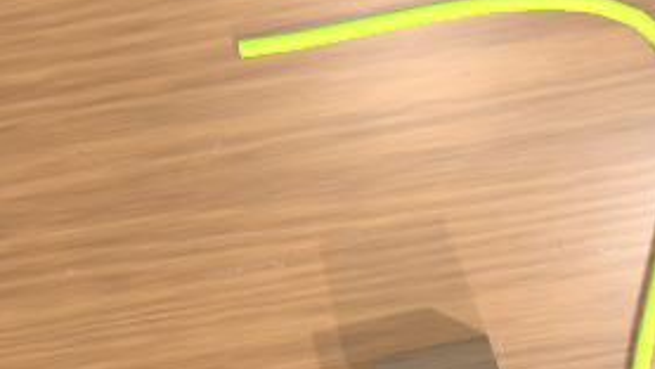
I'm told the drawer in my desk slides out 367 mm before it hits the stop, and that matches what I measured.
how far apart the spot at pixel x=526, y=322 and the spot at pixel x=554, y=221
39 mm
